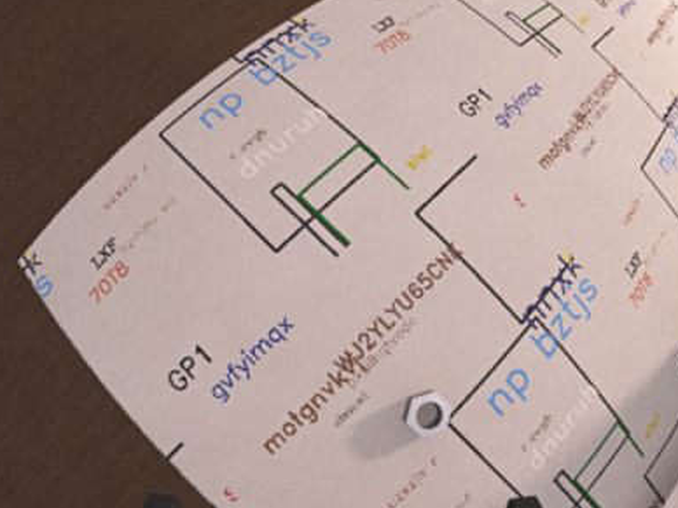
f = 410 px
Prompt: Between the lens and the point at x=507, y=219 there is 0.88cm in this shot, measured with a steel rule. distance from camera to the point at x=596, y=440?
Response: 17.9cm

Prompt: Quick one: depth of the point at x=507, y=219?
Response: 0.88cm can't be right. It looks like about 20.5cm.

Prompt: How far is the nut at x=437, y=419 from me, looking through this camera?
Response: 17.5cm

